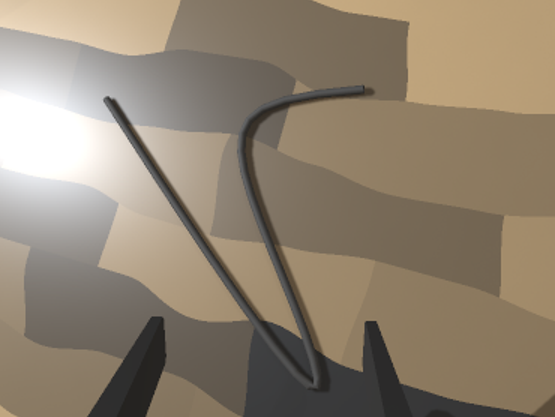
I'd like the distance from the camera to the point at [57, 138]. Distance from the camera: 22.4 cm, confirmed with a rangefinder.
I'll go with the given 22.4 cm.
